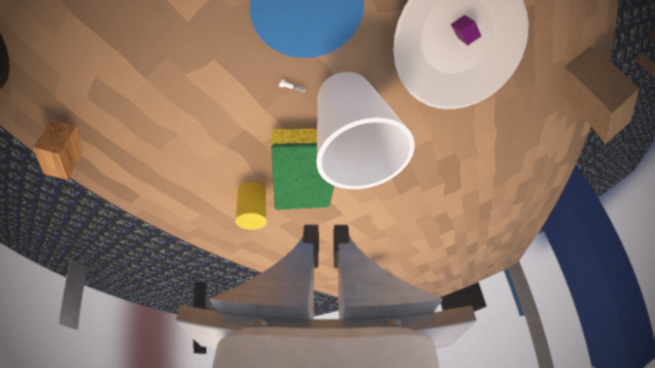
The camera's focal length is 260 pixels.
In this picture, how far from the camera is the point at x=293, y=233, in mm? 435 mm
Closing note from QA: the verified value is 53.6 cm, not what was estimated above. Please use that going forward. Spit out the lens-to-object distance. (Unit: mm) 536 mm
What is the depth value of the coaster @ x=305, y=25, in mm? 217 mm
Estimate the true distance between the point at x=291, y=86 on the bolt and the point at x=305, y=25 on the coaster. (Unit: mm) 71 mm
